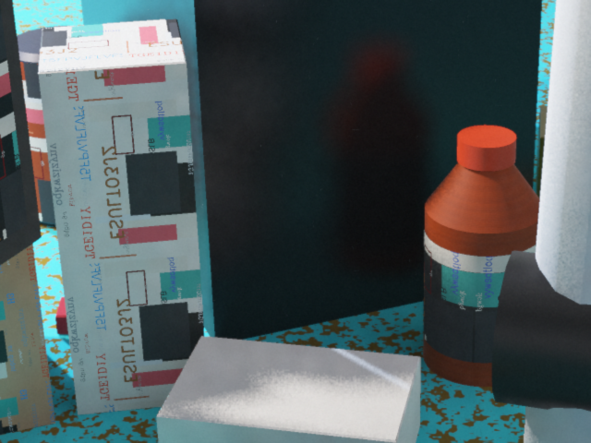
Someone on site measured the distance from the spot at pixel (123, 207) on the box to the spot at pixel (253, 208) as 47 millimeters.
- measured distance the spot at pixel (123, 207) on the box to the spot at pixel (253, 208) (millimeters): 47
